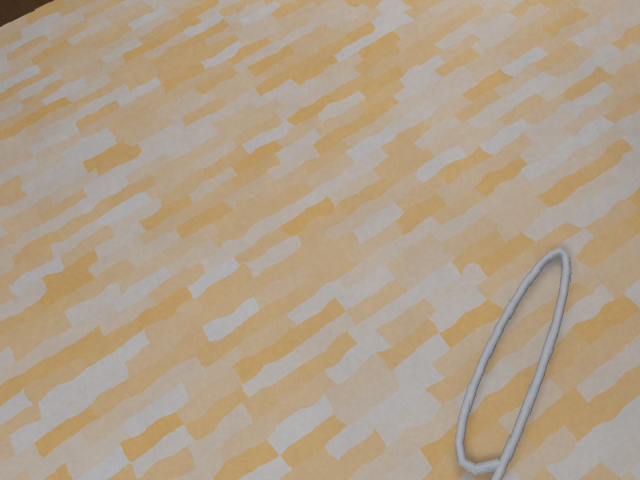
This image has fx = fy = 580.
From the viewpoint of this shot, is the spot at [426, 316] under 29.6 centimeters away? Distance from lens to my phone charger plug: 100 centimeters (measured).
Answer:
no
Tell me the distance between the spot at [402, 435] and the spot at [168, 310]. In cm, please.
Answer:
approx. 20.4 centimeters
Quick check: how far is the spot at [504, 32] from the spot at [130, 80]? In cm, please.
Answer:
approx. 37.7 centimeters
